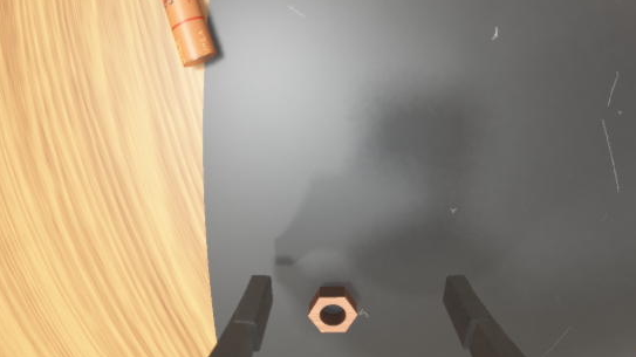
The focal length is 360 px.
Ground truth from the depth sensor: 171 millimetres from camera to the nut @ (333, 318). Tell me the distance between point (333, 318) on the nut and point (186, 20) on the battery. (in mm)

The straight-line distance between point (333, 318) on the nut and point (186, 20) on the battery is 155 millimetres.

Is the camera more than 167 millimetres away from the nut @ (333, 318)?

Yep.

